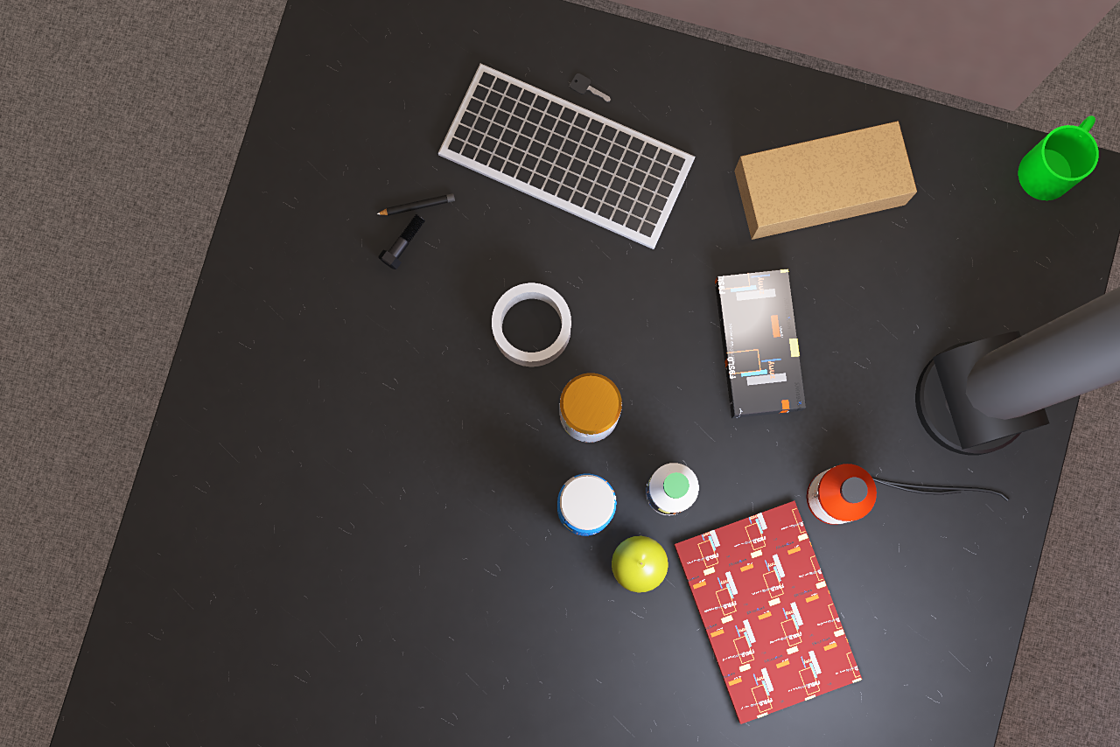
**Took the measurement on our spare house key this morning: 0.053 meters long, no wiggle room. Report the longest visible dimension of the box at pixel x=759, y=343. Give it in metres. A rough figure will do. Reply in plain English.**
Along its longest axis, the box at pixel x=759, y=343 measures 0.2 meters.

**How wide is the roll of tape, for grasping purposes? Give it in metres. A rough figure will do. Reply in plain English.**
The span of the roll of tape from edge to edge is 0.1 meters.

